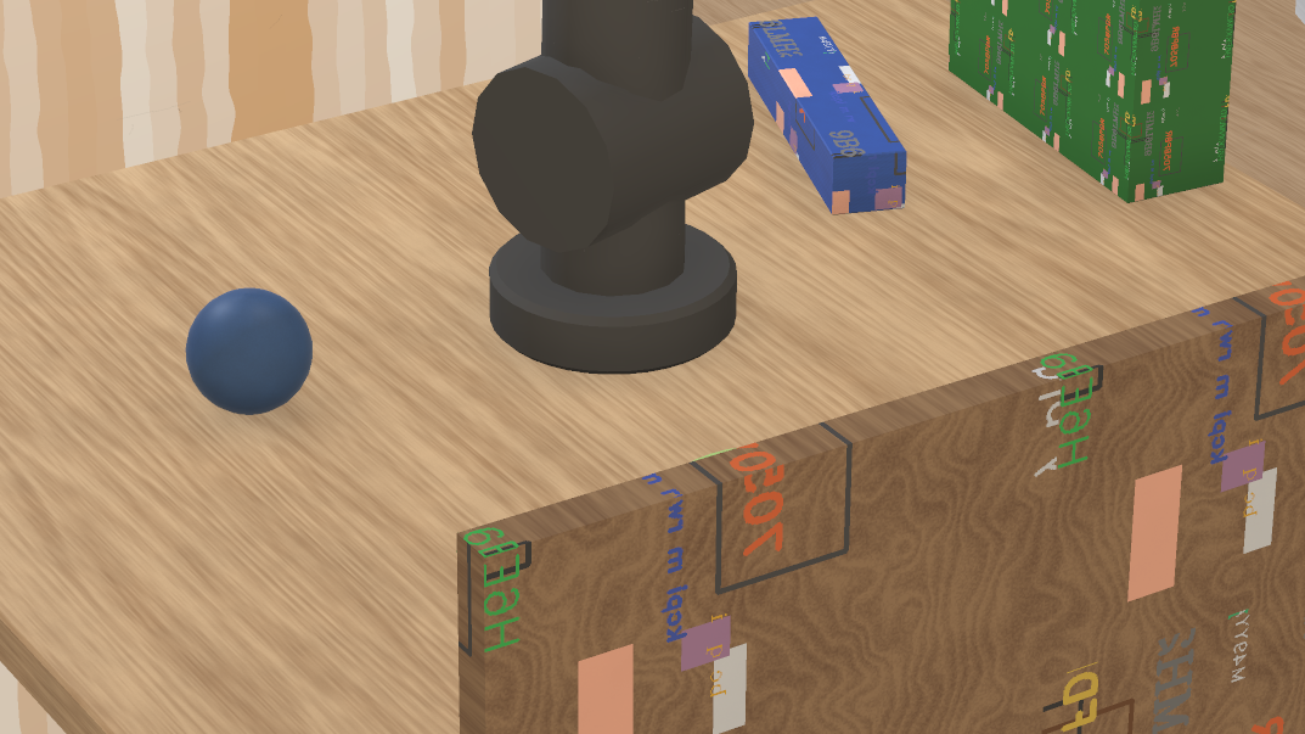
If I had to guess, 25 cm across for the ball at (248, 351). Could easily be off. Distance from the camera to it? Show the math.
Physical span ≈ 6.5 cm
Edge pixels: (186, 351), (311, 351)
Span in pixels = 311 − 186 = 125 px
Focal length ≈ 4230 px
Depth = focal length × physical span ÷ span in pixels = 4230 × 6.5 ÷ 125 = 220.0 cm
